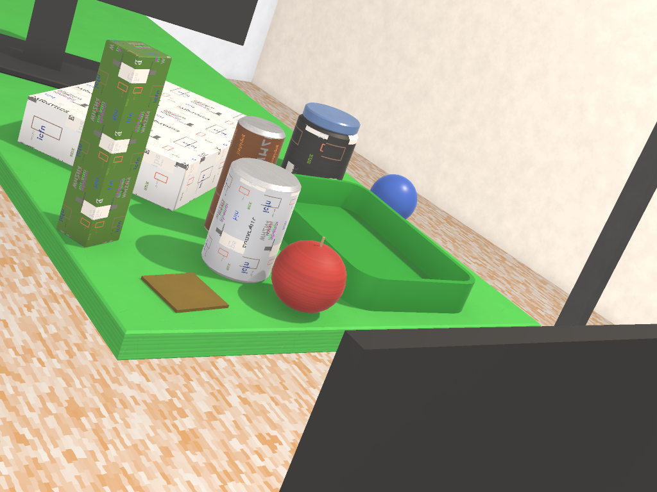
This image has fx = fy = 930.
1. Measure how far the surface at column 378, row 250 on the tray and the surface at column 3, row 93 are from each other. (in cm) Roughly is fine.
53cm
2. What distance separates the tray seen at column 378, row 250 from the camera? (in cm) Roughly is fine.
115cm
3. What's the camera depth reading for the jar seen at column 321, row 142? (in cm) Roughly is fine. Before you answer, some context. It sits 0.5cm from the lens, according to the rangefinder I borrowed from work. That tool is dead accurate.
0.5cm can't be right. It looks like about 126cm.
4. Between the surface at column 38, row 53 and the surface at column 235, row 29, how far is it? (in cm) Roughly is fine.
29cm
